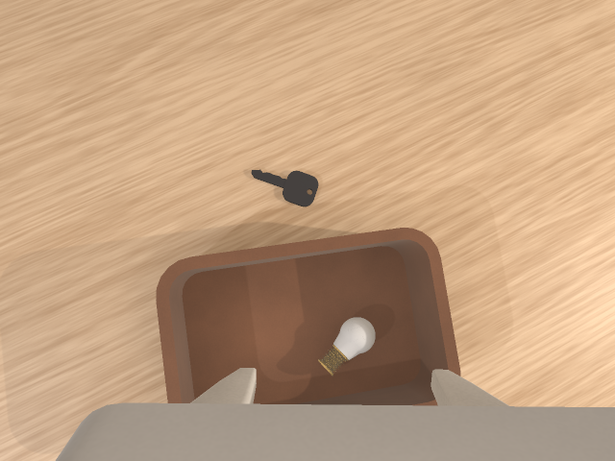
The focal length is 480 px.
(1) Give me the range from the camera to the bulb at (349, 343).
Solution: 29.4 cm
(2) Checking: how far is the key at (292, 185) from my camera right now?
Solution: 32 cm
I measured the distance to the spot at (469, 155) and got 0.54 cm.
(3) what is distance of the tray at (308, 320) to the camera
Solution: 31.2 cm
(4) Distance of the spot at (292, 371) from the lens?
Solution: 30.8 cm
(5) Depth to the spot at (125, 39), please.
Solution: 32.3 cm
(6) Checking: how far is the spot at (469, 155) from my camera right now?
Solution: Roughly 34 cm. The 0.54 cm figure must have the wrong number or unit.
